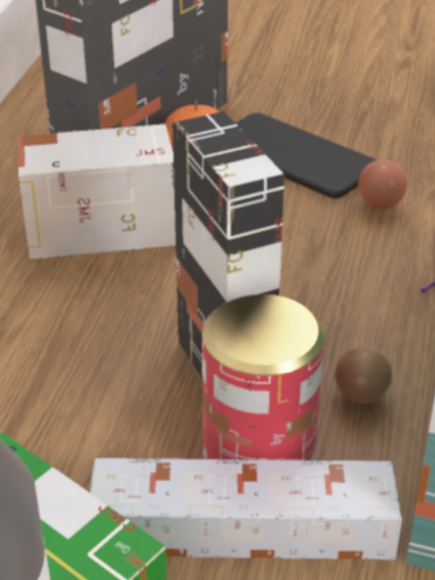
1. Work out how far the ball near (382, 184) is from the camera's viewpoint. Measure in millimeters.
Approx. 915 millimetres.
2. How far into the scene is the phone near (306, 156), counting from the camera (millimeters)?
Approx. 1000 millimetres.
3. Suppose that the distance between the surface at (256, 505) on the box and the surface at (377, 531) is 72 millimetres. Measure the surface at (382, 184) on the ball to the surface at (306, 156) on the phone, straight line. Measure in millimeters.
Approx. 108 millimetres.
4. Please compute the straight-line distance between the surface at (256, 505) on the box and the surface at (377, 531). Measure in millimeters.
72 millimetres.
